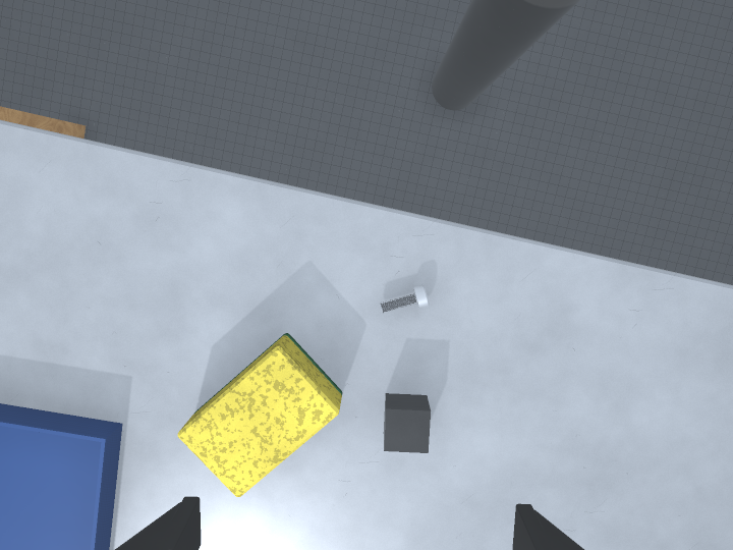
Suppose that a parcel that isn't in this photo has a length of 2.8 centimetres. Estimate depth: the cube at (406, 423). 37.5 centimetres
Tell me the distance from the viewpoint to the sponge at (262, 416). 36.8 centimetres
